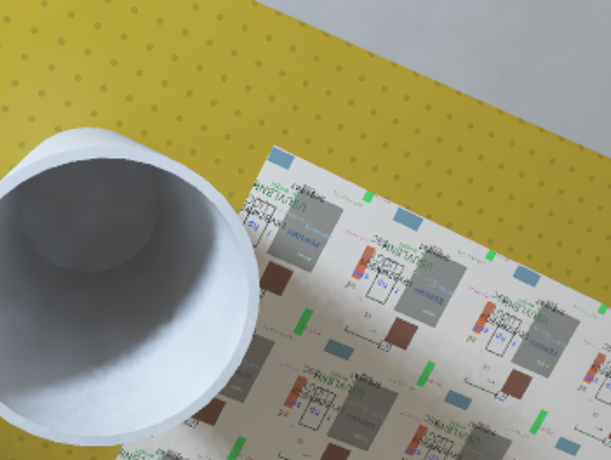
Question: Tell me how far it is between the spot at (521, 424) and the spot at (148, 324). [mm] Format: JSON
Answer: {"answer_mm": 192}

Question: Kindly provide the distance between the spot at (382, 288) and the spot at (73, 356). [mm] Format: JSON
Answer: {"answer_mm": 140}

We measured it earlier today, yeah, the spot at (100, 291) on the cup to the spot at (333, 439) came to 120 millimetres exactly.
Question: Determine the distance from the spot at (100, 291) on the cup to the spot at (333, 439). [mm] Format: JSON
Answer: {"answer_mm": 120}

